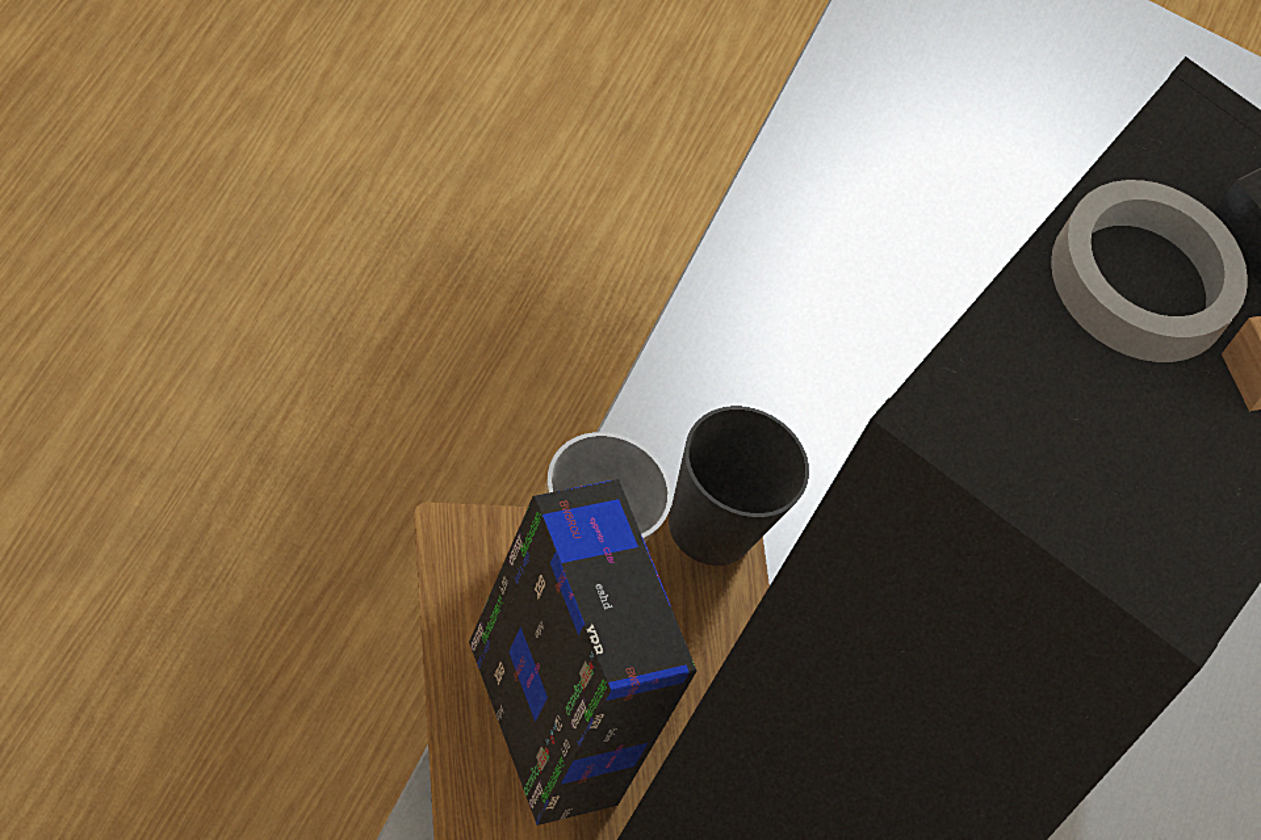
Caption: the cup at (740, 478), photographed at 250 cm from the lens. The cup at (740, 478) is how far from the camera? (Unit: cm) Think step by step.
Distance from the camera = 250.0 cm (from the question)
There's nothing to calculate: the depth is 250.0 cm.
